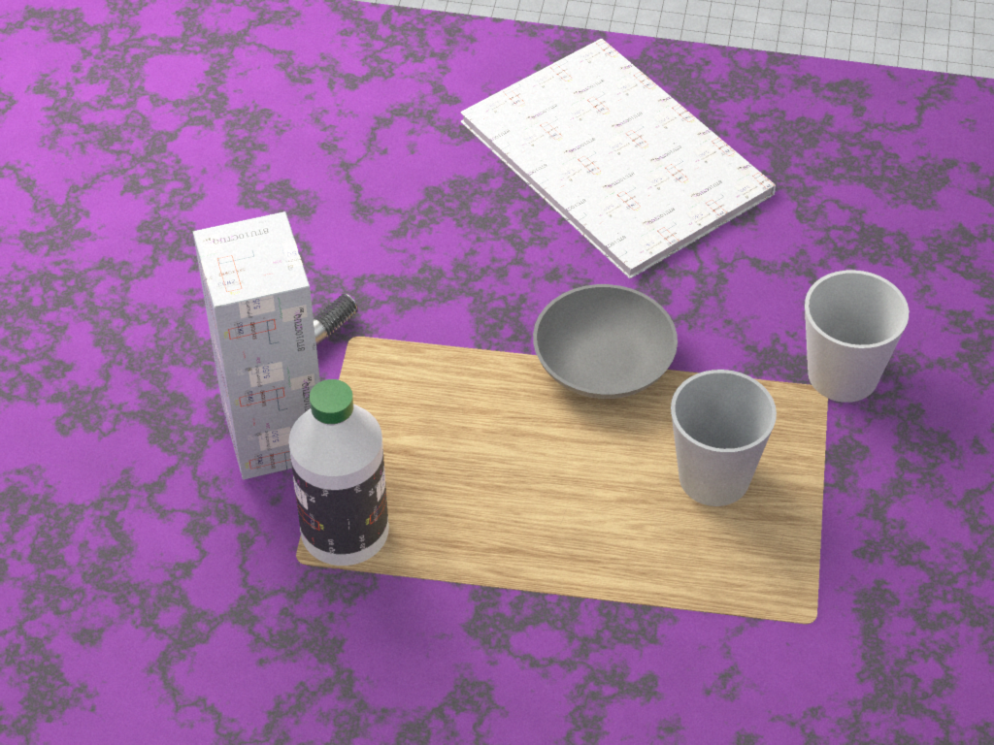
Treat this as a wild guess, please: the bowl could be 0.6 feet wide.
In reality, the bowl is 0.4 feet wide.
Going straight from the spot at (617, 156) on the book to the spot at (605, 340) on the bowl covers 0.7 feet.
